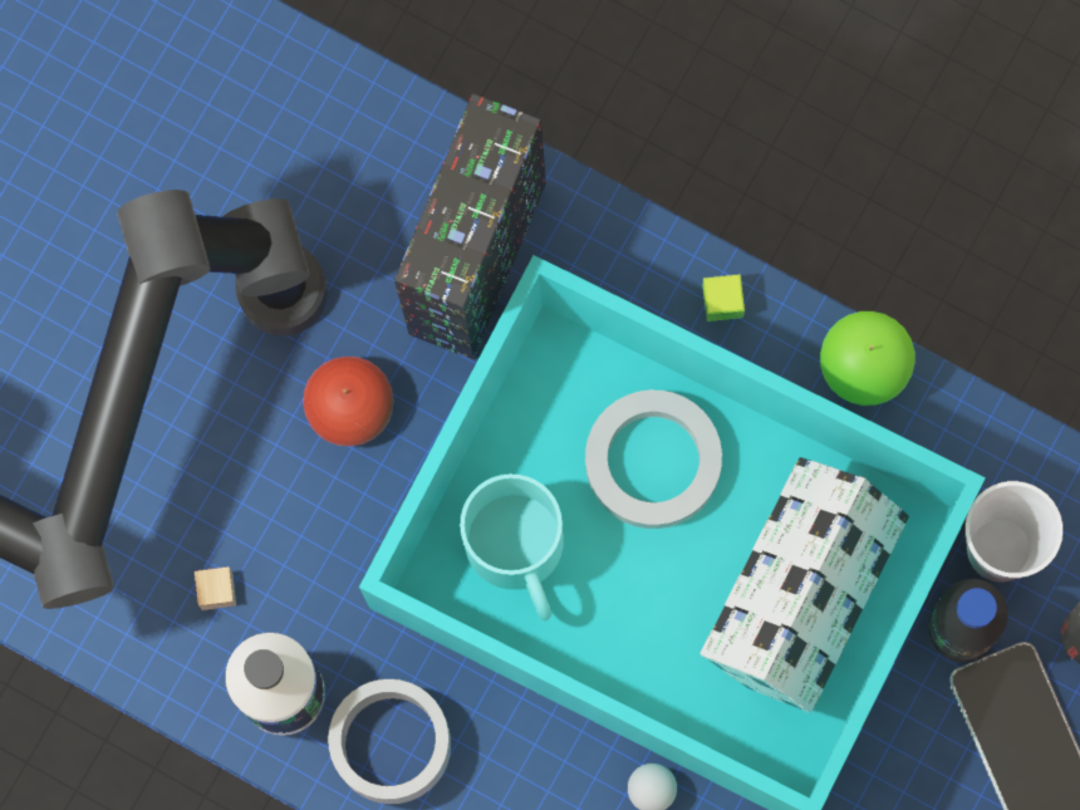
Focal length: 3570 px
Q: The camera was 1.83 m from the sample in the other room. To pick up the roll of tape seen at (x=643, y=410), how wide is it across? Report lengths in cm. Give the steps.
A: Depth ≈ 291.5 cm
Opposite edges: (585, 459), (721, 459)
Span in pixels = 721 − 585 = 136 px
Physical span = depth × span in pixels / focal length = 291.5 × 136 / 3570 = 11.1 cm
